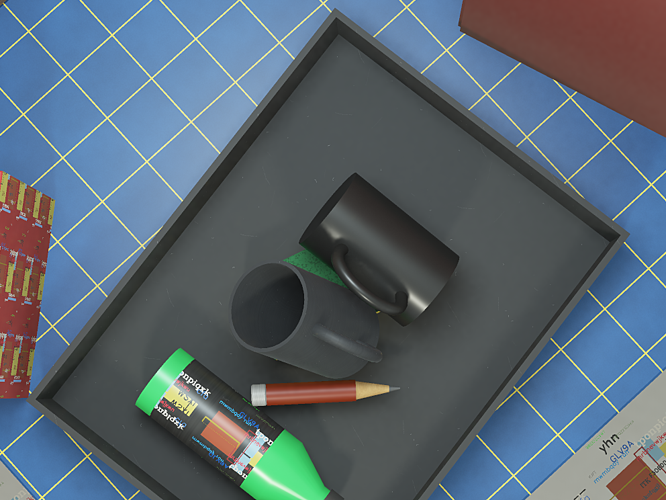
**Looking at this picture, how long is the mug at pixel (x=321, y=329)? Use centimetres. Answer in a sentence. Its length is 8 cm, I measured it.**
No need to estimate: it's 8 cm.

